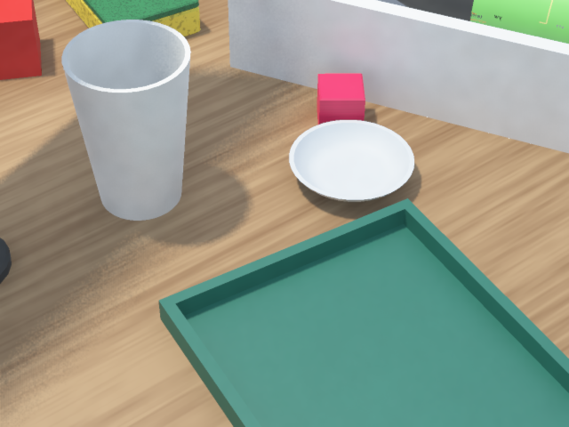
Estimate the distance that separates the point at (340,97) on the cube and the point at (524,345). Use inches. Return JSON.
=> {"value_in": 8.5}
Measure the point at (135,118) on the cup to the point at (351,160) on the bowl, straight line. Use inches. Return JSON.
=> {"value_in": 6.5}
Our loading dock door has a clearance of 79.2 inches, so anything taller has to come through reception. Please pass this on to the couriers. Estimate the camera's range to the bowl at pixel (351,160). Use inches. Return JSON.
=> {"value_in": 28.4}
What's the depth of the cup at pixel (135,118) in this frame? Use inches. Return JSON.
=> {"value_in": 24.3}
